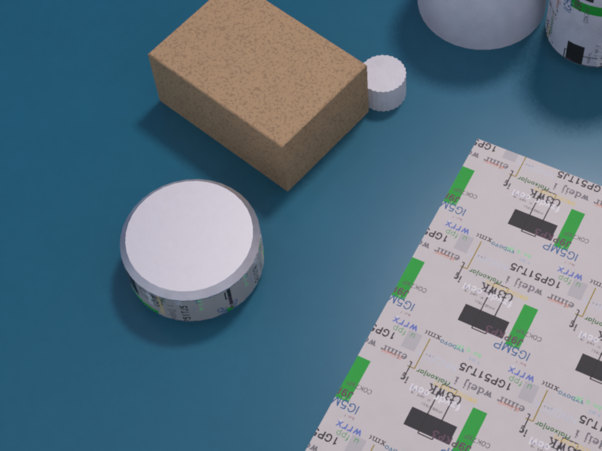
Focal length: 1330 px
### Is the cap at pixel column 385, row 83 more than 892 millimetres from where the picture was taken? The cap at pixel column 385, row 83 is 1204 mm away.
yes

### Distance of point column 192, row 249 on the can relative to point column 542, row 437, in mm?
The vector from point column 192, row 249 on the can to point column 542, row 437 has a length of 321 millimetres.

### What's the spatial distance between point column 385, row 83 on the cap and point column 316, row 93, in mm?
The Euclidean distance from point column 385, row 83 on the cap to point column 316, row 93 measures 84 millimetres.

